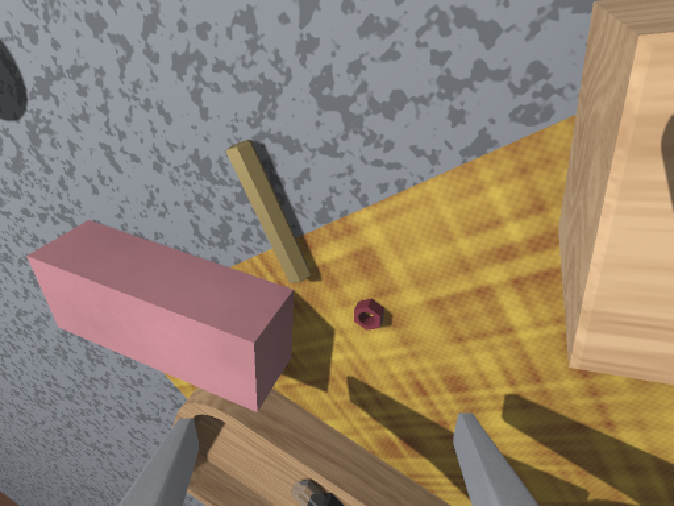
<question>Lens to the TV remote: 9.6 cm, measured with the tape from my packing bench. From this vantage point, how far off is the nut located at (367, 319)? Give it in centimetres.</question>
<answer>approx. 15.1cm</answer>
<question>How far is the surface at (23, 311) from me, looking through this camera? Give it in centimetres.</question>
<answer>approx. 26.1cm</answer>
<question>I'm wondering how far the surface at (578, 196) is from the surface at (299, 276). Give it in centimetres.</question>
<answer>approx. 9cm</answer>
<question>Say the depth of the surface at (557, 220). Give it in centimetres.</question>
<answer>approx. 10.9cm</answer>
